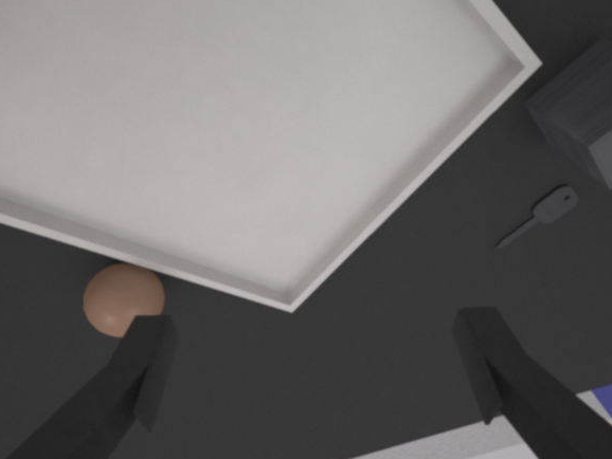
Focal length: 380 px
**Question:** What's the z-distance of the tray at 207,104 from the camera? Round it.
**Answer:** 17 cm

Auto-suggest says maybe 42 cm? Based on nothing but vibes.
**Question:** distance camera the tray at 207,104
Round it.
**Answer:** 17 cm

